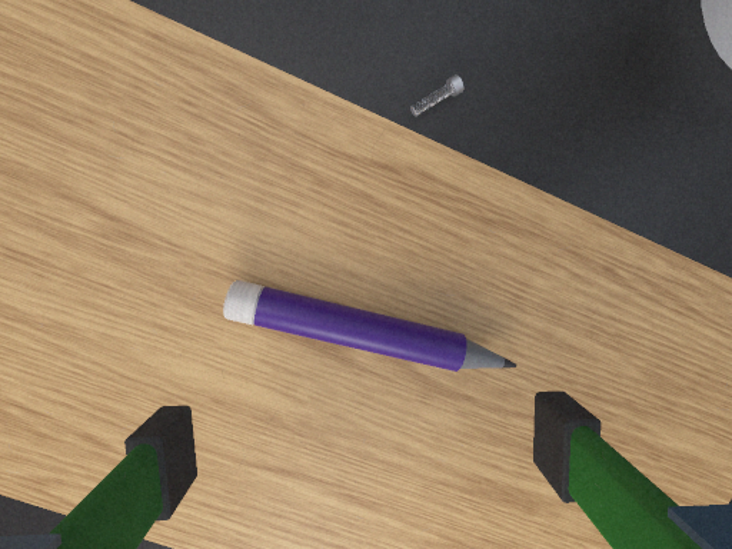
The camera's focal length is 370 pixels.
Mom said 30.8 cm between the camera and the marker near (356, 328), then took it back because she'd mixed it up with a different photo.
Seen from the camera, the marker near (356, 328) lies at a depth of 16 cm.
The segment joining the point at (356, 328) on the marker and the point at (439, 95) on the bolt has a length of 10.7 cm.
